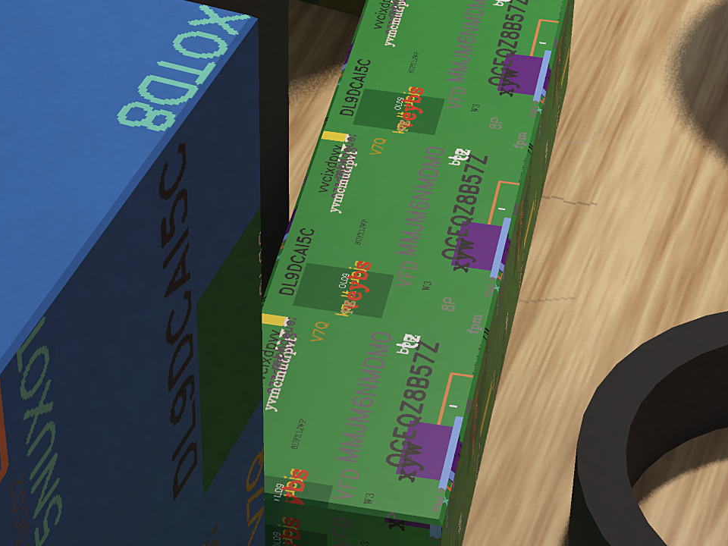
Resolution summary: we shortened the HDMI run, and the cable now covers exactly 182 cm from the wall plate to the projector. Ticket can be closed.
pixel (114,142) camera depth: 34 cm.
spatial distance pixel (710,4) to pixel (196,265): 30 cm.
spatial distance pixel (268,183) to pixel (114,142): 19 cm.
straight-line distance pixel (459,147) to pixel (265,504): 11 cm.
